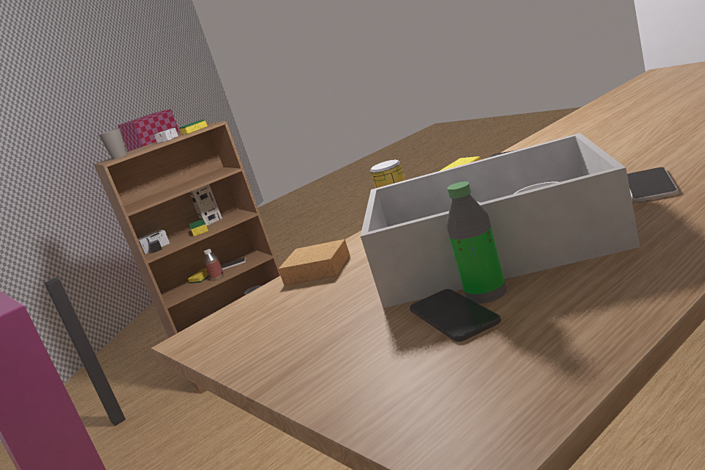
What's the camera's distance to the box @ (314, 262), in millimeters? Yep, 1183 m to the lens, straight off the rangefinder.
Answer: I think there's been a mix-up: it looks like 1183 millimeters, not 1183 m.
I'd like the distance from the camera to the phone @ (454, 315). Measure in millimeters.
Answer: 880 millimeters.
